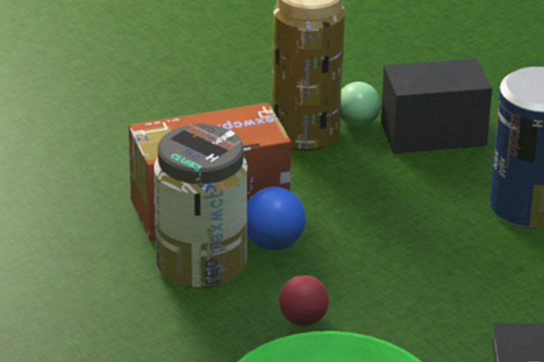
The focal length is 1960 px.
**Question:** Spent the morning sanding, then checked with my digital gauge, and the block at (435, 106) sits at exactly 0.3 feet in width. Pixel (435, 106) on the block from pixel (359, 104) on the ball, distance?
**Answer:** 0.2 feet

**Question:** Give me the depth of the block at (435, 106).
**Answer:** 5.3 feet

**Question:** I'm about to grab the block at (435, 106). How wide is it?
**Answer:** 0.3 feet

